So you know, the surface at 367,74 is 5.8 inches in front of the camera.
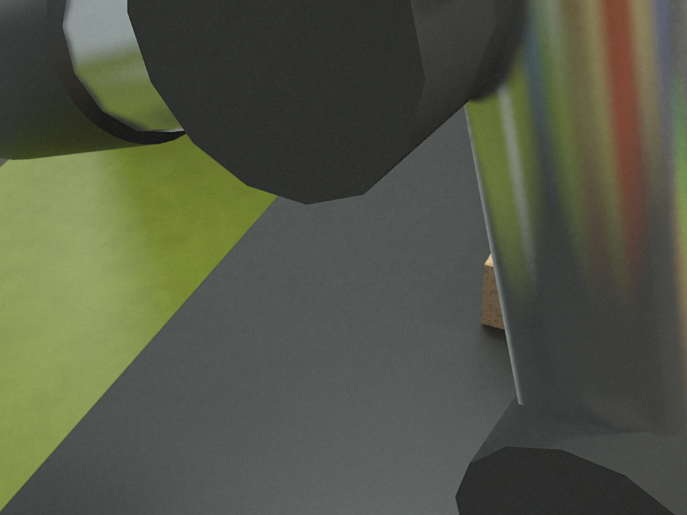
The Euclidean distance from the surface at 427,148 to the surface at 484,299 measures 7.1 inches.
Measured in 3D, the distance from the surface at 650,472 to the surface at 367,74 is 4.2 inches.
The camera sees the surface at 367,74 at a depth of 5.8 inches.
